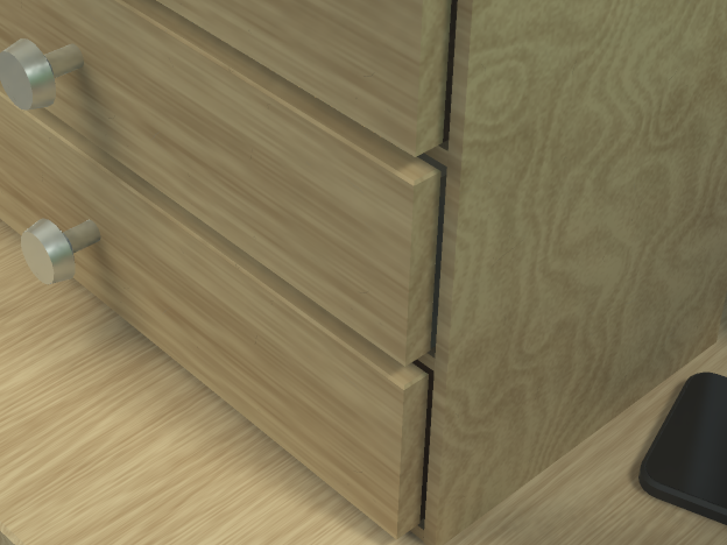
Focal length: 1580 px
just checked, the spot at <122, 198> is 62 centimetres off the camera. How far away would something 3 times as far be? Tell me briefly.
That would be 186 centimetres.

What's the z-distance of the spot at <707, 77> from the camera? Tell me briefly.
Depth: 55.5 centimetres.

